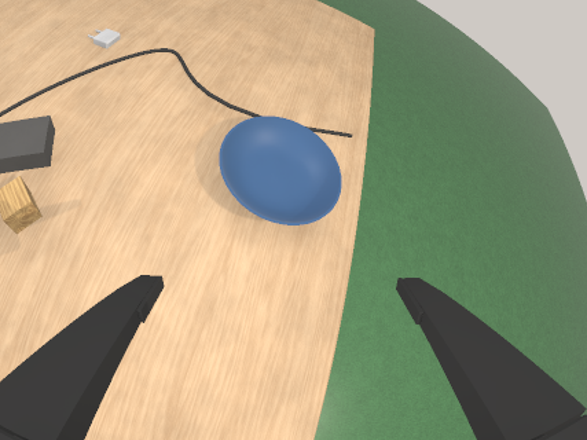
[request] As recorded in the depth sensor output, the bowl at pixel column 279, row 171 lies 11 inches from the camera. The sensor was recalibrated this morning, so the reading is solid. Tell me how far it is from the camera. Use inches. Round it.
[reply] 11
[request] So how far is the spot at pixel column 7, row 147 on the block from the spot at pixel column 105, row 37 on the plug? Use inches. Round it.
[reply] 7
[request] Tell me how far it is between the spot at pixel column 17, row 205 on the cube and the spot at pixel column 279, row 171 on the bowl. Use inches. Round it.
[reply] 9
